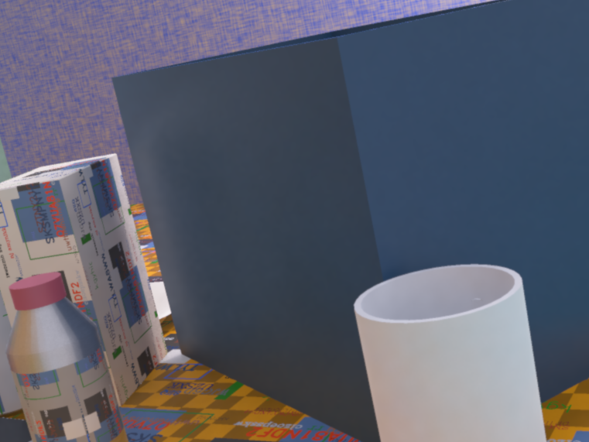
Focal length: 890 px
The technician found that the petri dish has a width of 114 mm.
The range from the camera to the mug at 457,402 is 363 mm.
